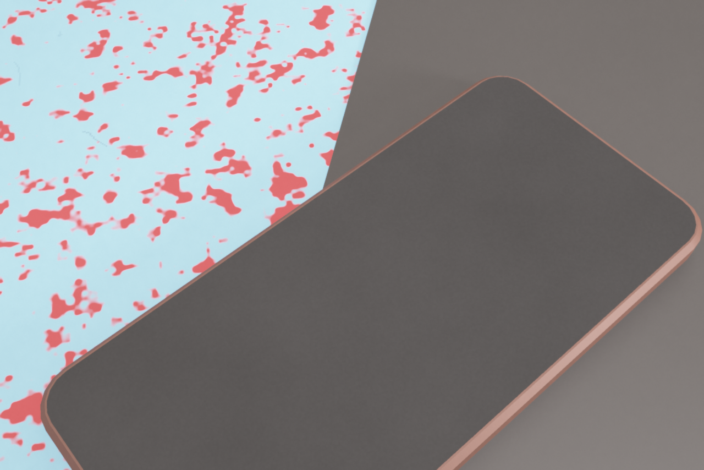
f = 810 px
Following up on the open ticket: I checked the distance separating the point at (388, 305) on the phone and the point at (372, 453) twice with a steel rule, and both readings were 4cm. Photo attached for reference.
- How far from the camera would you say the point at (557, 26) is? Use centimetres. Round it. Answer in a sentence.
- In camera coordinates, the point at (557, 26) has a depth of 28cm.
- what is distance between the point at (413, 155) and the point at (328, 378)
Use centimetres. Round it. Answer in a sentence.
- Between the point at (413, 155) and the point at (328, 378), the distance is 8cm.
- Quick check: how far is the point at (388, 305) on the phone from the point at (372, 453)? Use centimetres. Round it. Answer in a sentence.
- In the real scene, the point at (388, 305) on the phone and the point at (372, 453) are separated by 4cm, point to point.
